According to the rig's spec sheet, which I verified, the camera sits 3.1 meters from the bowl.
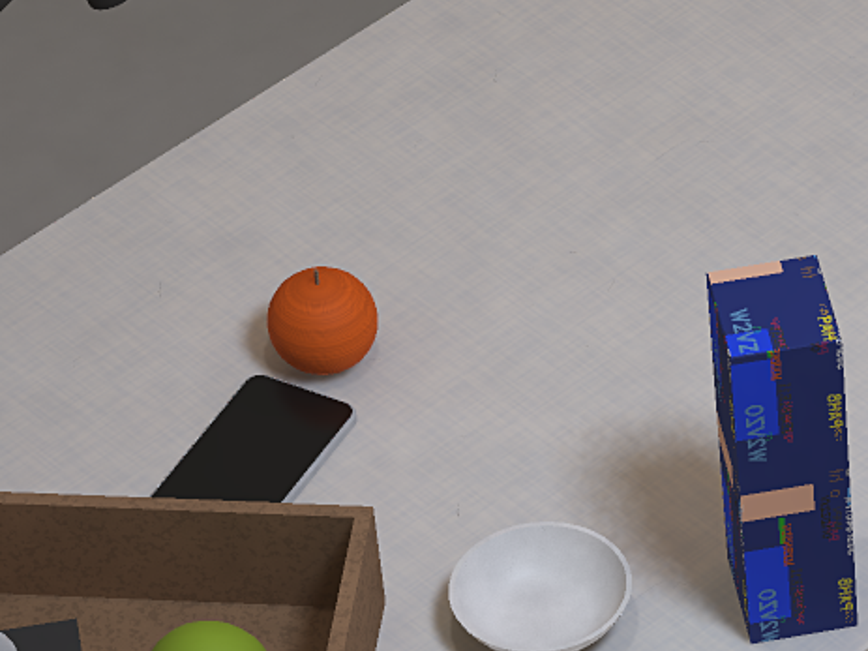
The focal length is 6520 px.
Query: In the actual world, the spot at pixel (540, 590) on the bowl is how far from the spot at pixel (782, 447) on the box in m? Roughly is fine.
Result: Around 0.2 meters
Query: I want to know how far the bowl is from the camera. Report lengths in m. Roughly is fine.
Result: 3.1 meters
